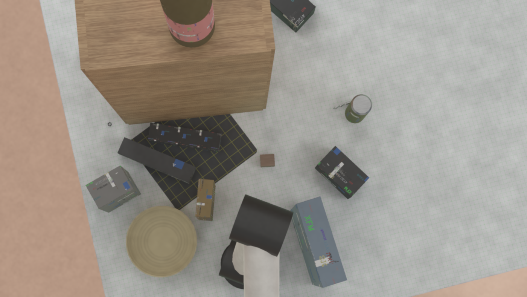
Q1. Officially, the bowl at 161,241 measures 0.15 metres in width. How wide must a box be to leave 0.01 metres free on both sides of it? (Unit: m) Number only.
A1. 0.17

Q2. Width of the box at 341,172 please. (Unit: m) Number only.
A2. 0.06

